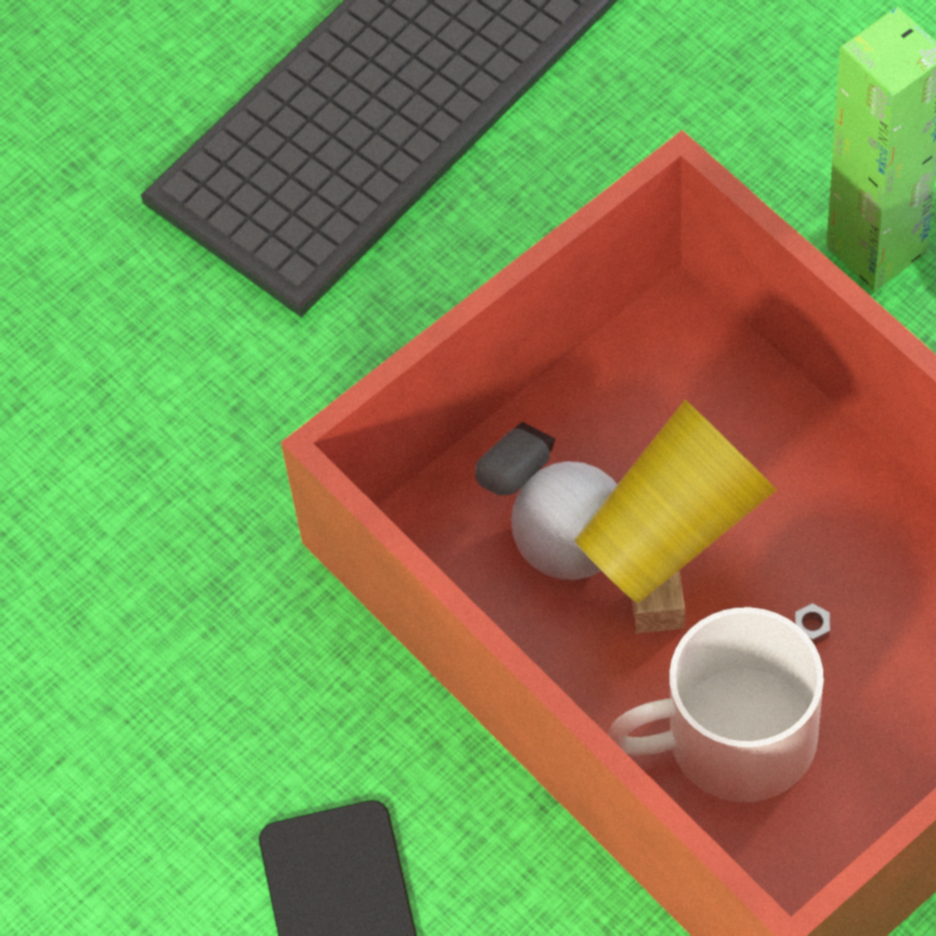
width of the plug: 0.03 metres
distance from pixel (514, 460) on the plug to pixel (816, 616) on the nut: 0.19 metres
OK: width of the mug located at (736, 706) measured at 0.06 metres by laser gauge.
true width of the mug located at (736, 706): 0.06 metres
